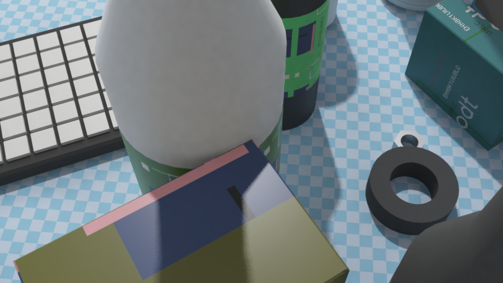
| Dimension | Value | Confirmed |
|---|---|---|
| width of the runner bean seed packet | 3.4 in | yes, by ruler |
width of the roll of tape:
2.3 in
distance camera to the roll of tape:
15.5 in
